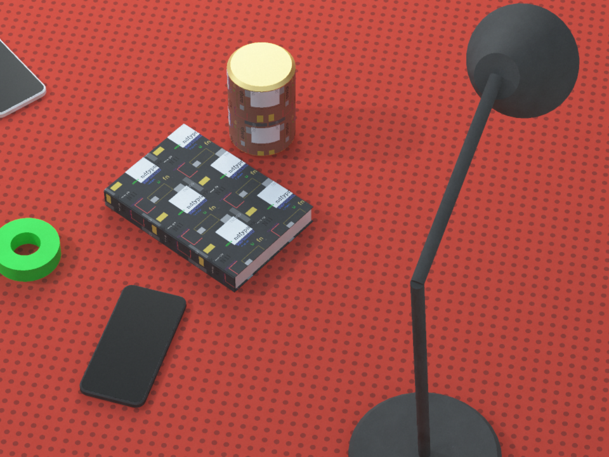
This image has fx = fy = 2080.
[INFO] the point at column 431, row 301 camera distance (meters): 2.16
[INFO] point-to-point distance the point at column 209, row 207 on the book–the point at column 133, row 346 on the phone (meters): 0.19
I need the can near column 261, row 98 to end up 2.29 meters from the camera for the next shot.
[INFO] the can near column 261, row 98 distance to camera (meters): 2.22
